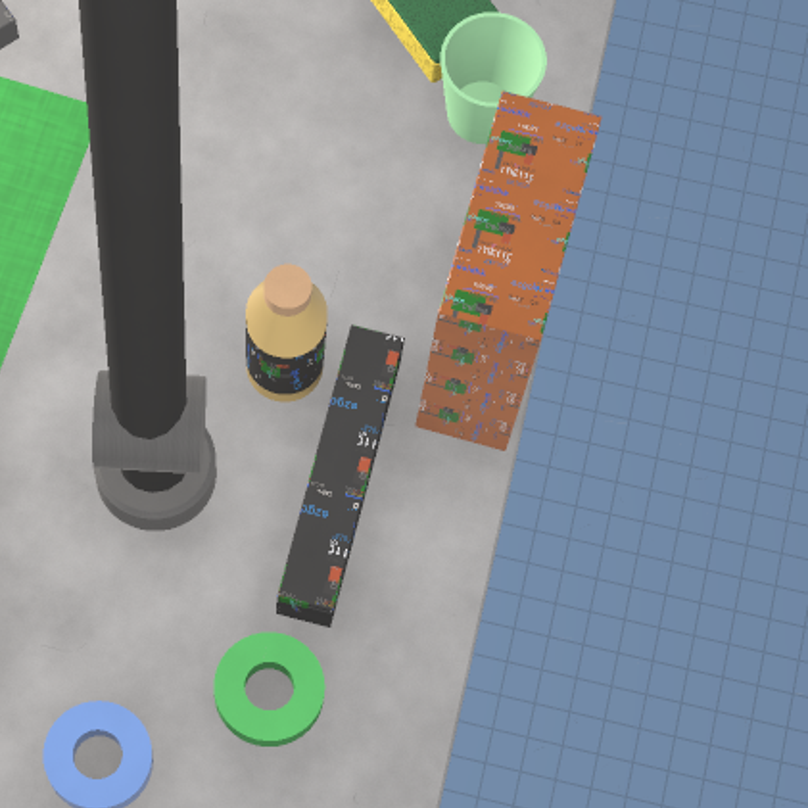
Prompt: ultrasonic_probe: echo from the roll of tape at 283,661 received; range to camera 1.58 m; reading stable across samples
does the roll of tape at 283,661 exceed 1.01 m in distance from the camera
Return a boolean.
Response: True

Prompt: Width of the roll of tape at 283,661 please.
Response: 0.07 m

